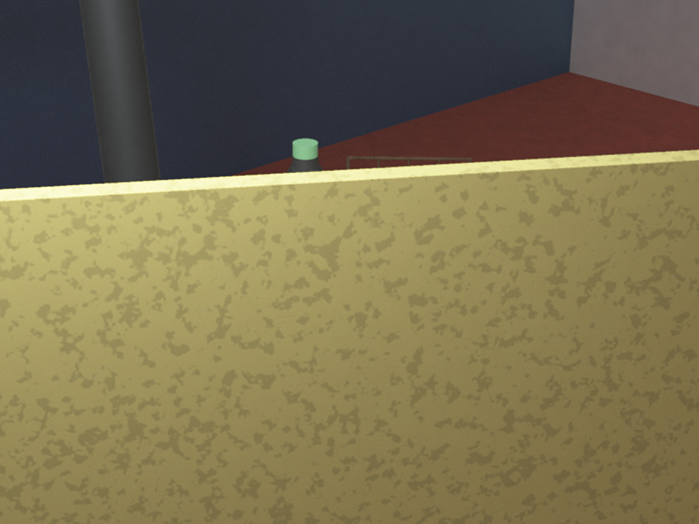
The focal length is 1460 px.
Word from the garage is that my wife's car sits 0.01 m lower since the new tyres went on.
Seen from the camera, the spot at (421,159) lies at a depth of 2.37 m.
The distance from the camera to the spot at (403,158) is 2.37 m.
